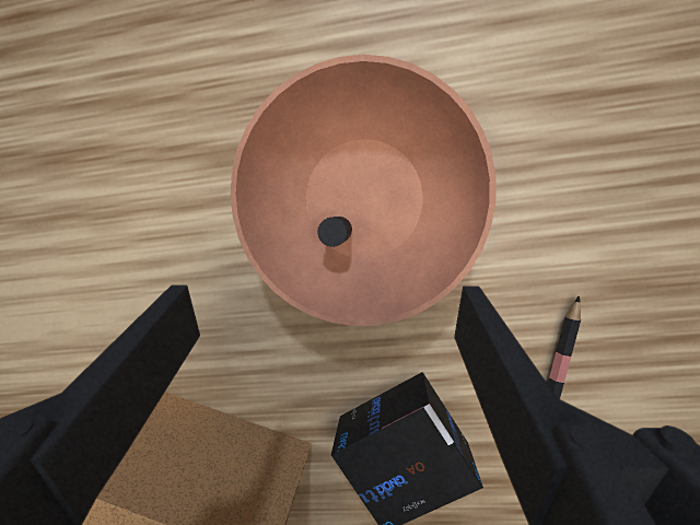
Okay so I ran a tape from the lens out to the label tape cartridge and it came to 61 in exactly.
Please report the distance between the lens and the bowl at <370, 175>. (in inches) 8 in.
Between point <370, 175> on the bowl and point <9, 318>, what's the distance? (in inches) 11 in.
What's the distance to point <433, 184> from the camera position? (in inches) 8 in.
